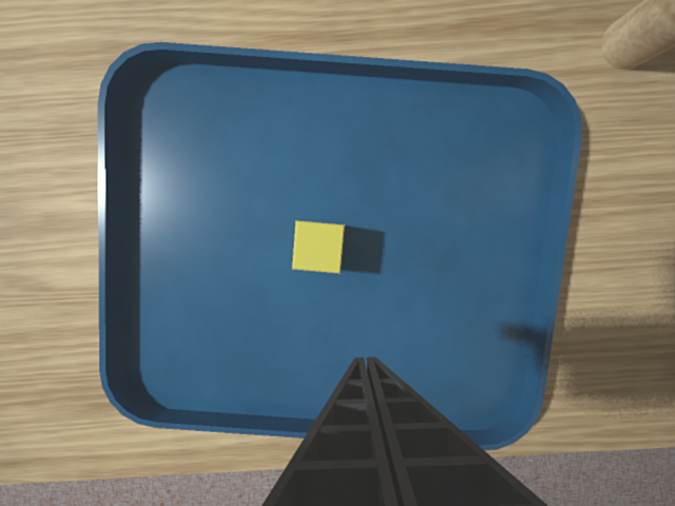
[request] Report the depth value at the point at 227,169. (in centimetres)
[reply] 20.9
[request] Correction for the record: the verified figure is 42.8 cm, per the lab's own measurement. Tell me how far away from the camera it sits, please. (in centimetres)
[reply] 42.8
